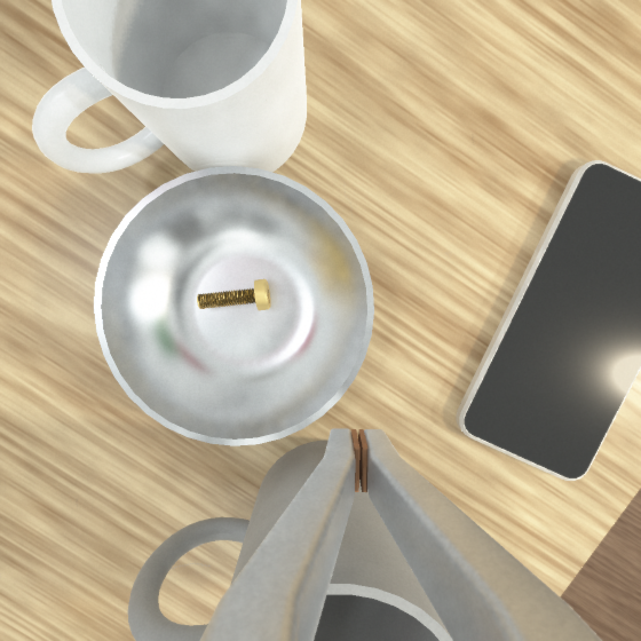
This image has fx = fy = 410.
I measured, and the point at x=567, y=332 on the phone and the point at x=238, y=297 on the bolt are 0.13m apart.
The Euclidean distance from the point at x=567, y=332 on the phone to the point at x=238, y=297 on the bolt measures 0.13m.
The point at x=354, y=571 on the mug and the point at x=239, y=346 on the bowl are 0.096m apart.
